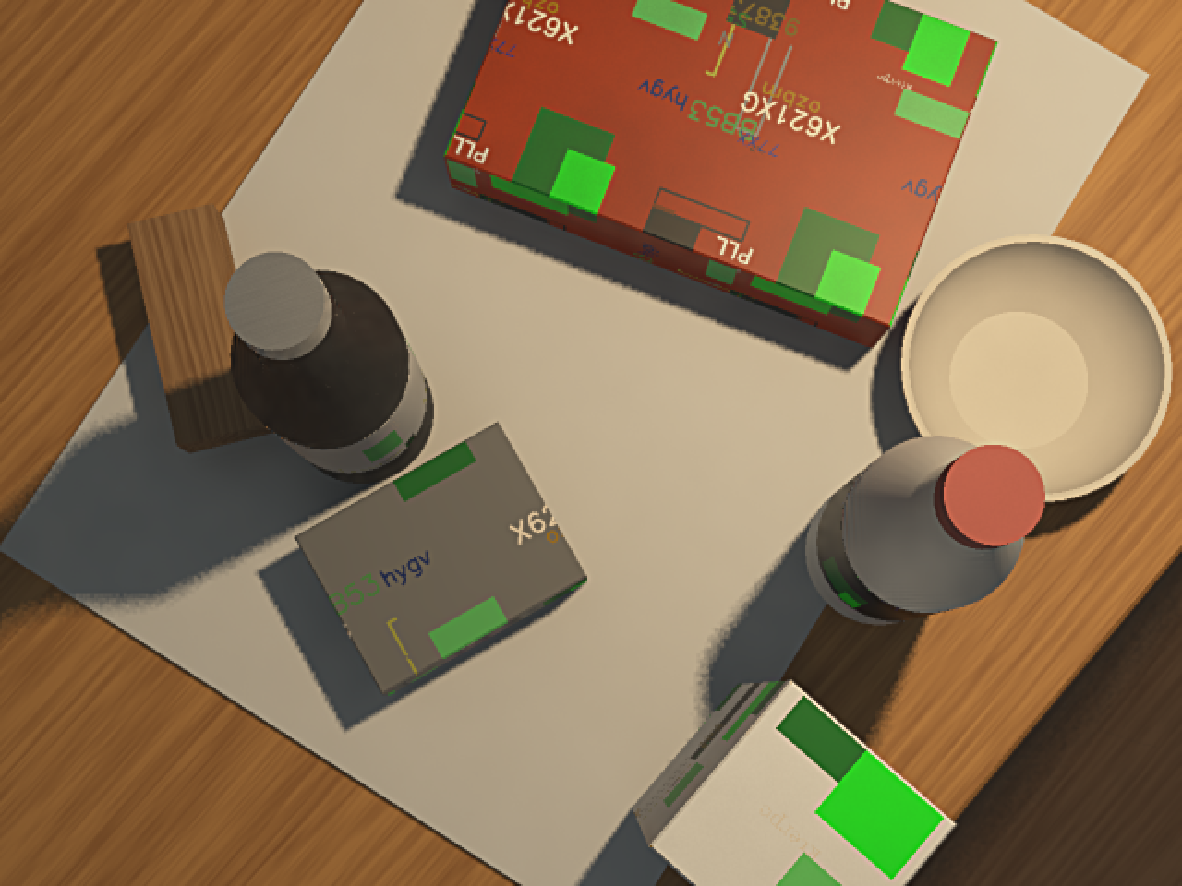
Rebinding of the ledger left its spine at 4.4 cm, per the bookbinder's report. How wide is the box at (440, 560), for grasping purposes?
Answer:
9.2 cm
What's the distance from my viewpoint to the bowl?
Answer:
81.1 cm
